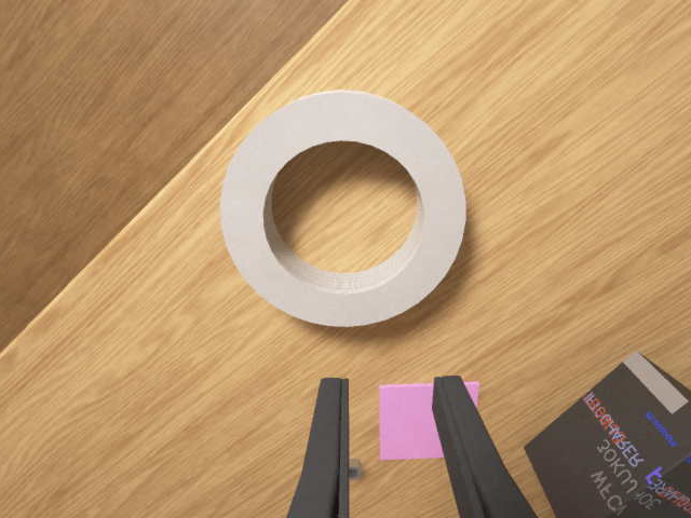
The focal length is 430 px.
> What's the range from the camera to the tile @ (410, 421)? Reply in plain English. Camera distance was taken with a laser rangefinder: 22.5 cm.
It's 22.5 cm.
